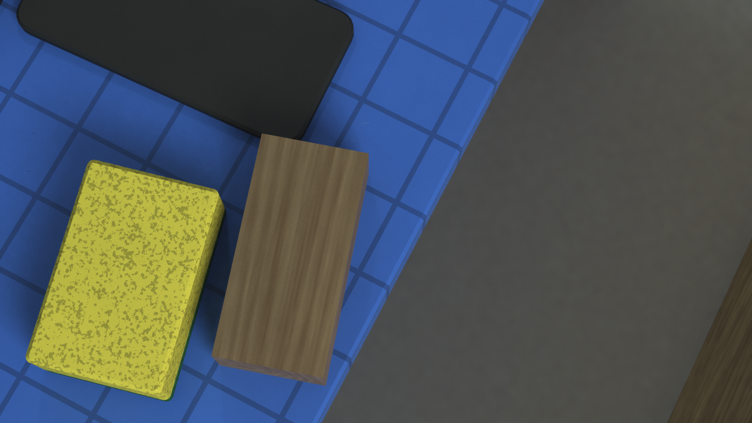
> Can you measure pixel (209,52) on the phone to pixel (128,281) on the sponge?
12.7 cm
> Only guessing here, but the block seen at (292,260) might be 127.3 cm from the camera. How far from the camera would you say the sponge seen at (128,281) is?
55.4 cm
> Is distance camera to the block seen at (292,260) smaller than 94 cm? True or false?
true
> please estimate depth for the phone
60.9 cm
